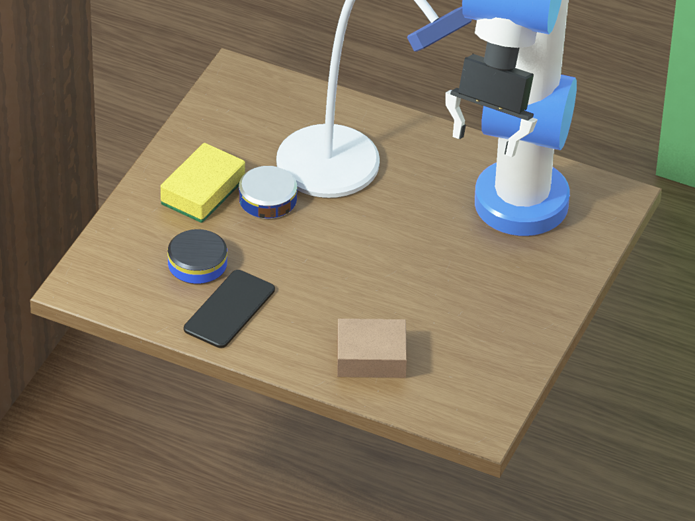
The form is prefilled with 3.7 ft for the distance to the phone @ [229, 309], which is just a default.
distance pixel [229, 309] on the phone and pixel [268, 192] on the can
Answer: Just about 0.7 ft.
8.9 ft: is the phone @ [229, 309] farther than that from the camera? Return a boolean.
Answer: True
